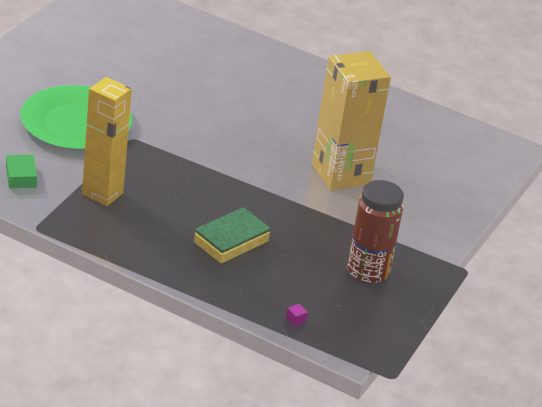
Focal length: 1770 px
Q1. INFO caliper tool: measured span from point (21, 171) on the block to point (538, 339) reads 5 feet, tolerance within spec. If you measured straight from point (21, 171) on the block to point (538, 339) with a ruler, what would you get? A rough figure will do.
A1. 5 feet.

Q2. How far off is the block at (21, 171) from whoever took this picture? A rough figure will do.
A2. 8 feet.

